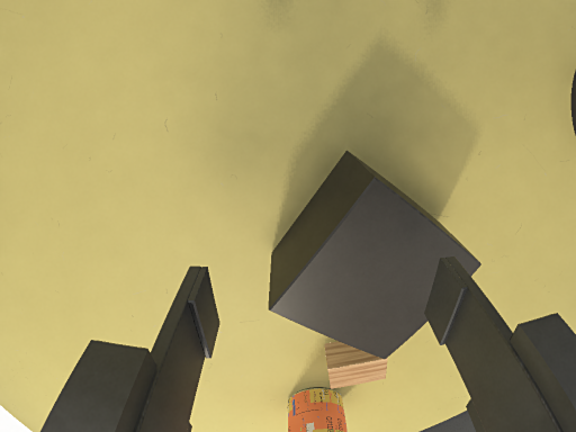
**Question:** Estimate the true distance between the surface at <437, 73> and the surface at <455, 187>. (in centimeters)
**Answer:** 7.1 centimeters

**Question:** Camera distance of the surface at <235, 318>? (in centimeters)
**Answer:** 20.5 centimeters

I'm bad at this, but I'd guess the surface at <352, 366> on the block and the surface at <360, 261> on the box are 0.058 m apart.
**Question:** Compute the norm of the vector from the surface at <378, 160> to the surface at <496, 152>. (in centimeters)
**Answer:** 8.6 centimeters

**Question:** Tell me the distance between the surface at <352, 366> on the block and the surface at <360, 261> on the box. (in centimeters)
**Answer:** 11.5 centimeters

